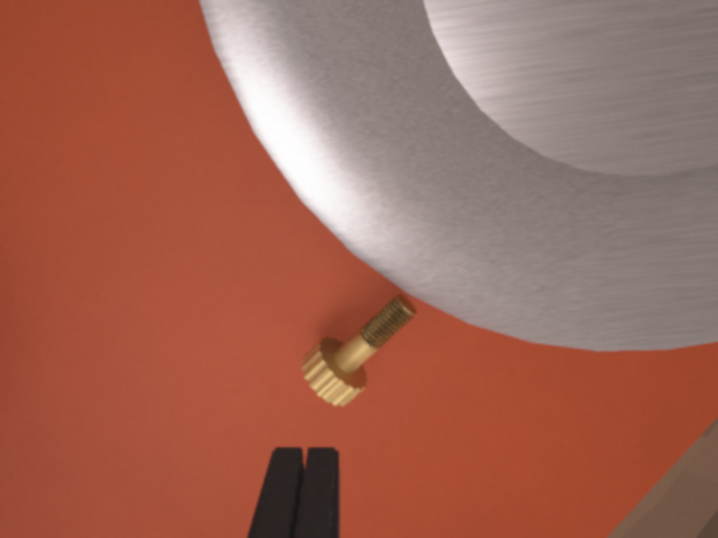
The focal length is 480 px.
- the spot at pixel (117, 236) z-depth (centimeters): 14
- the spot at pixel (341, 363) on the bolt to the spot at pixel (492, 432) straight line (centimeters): 6
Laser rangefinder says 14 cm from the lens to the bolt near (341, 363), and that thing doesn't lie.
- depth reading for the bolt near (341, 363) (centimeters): 14
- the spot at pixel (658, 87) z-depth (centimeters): 12
